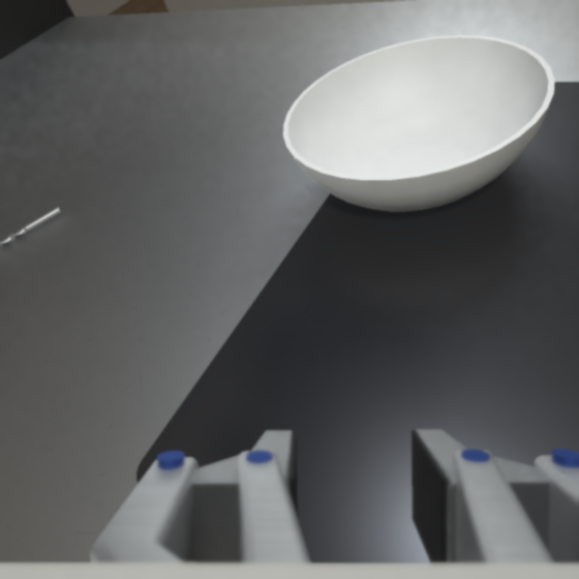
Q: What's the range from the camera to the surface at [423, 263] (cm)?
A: 28.8 cm
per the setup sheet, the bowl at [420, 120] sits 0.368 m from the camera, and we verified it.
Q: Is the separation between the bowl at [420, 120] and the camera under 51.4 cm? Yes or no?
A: Yes
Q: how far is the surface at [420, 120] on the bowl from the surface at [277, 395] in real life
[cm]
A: 23.4 cm
